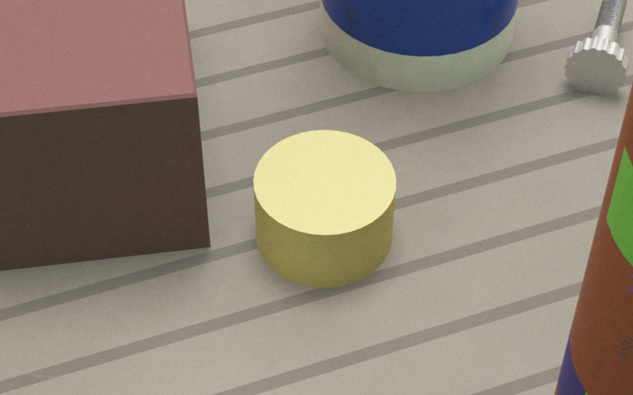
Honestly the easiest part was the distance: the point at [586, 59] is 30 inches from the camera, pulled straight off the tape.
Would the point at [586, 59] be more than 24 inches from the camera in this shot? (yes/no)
Yes.
